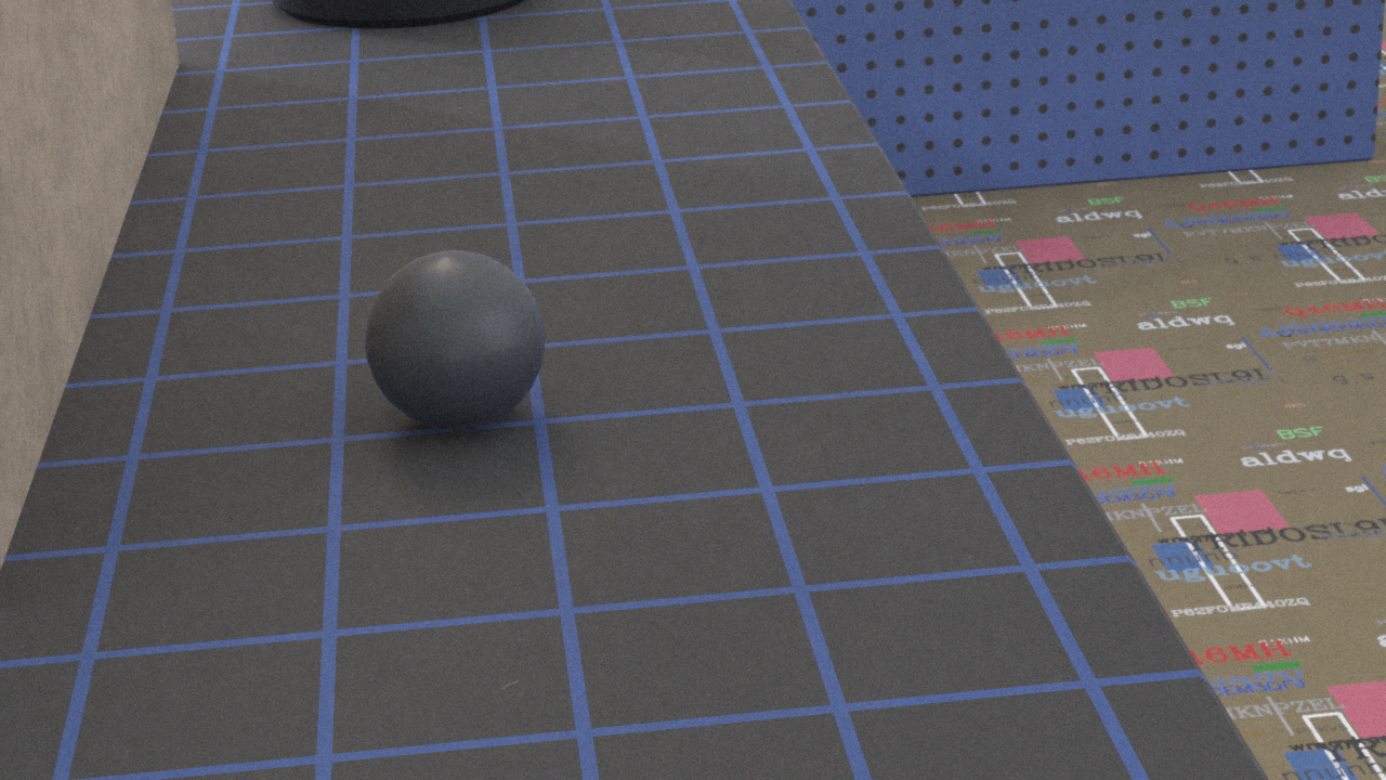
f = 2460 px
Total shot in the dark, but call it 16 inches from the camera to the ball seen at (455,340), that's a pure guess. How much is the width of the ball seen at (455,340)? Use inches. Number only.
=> 1.5
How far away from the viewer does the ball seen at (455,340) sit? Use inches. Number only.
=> 20.8
